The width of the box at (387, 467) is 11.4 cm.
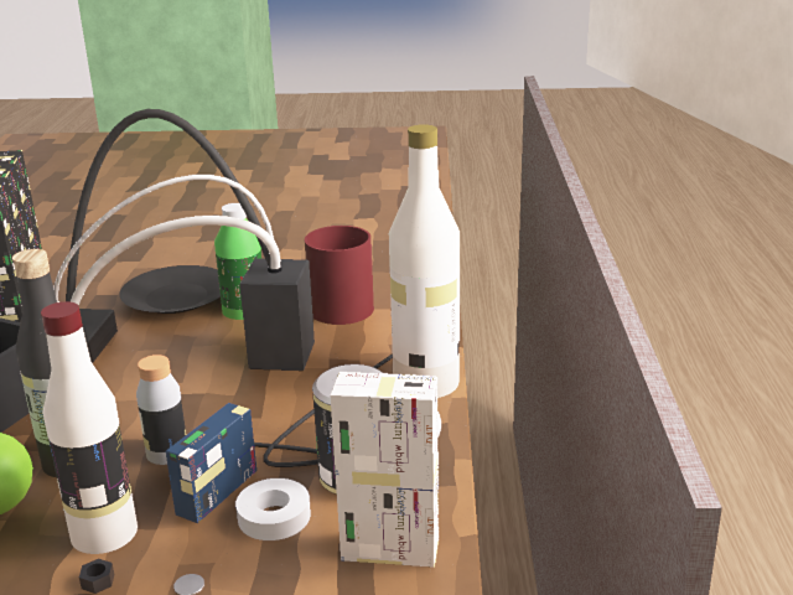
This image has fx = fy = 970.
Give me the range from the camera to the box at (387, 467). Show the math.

Actual span = 11.4 cm, as given
Edges: (335, 470), (436, 469)
Span in pixels = √((436 − 335)² + (470 − 469)²) = 101 px
Depth = focal length × actual span / span in pixels = 970 × 11.4 / 101 = 109.5 cm
